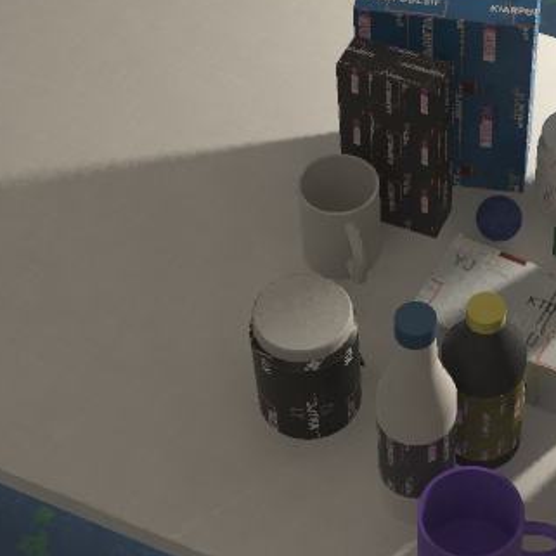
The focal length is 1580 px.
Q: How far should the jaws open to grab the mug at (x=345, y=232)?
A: 69 mm.
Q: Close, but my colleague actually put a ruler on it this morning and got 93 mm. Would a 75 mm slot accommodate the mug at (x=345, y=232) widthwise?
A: No.
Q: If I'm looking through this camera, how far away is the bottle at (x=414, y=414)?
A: 1543 mm.
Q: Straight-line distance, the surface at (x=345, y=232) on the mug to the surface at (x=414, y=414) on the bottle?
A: 360 mm.
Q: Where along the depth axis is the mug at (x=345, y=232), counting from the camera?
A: 1844 mm.
